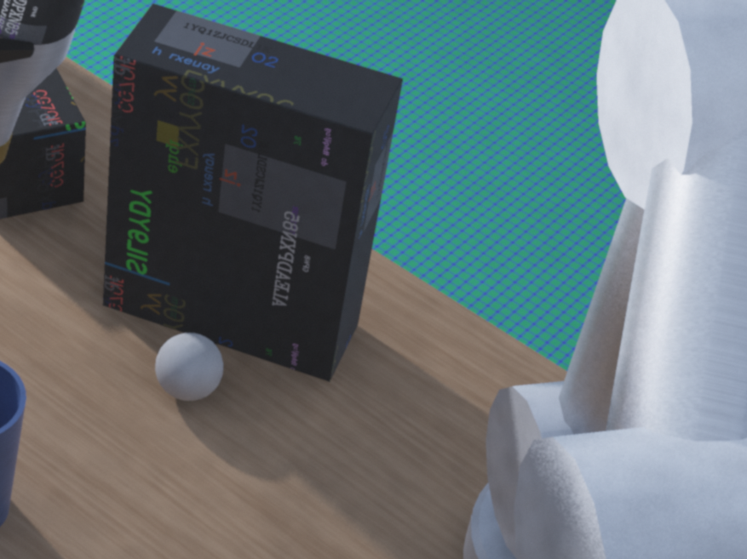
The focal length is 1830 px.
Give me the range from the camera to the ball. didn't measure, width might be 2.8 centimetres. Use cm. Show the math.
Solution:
Actual span ≈ 4.2 cm
Edges: (155, 366), (222, 366)
Span in the image = 222 − 155 = 67 px
Depth = focal length × actual span ÷ span in the image = 1830 × 4.2 ÷ 67 = 114.7 cm
